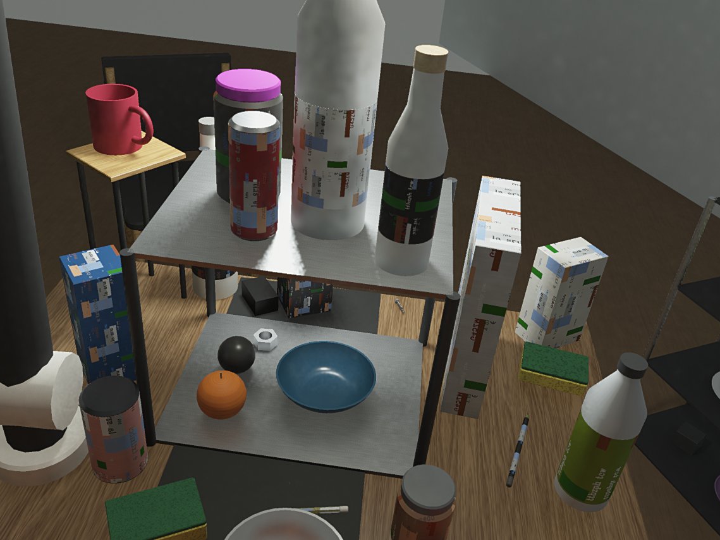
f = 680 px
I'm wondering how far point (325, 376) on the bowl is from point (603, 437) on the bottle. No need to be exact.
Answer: 16 inches
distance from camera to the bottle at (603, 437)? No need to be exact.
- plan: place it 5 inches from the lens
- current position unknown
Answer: 31 inches
